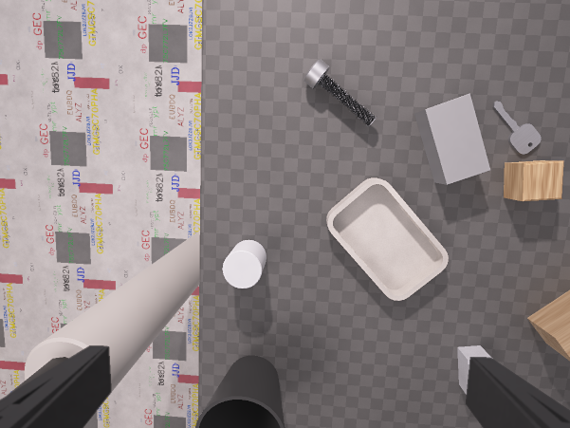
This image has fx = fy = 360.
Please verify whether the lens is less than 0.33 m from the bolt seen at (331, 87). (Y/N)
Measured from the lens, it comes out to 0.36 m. N.
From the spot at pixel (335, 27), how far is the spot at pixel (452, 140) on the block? Approx. 0.16 m.
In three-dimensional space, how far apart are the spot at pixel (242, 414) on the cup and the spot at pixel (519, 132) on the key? Approx. 0.43 m.
